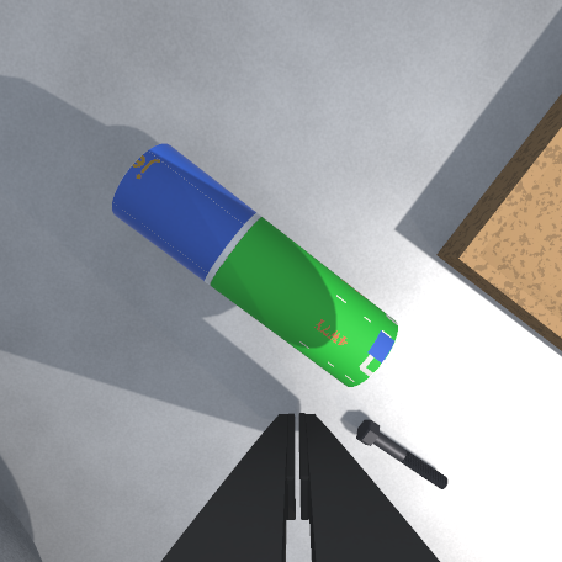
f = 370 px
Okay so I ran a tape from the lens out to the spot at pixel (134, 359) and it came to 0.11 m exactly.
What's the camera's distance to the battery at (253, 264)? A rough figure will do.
About 0.08 m

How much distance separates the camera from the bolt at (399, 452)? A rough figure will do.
About 0.11 m

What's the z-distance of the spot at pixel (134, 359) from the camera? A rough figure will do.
0.11 m

